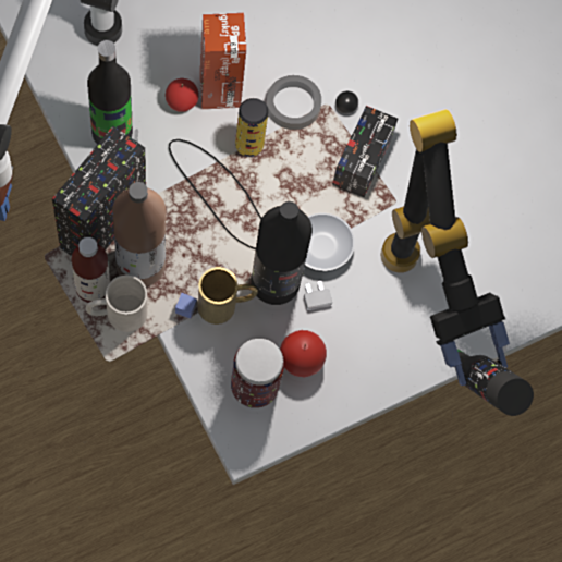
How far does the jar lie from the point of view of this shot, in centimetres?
251 centimeters
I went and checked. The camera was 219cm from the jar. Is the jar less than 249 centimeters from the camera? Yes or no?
Yes
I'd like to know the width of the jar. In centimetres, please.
7 centimeters
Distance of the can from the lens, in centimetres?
234 centimeters
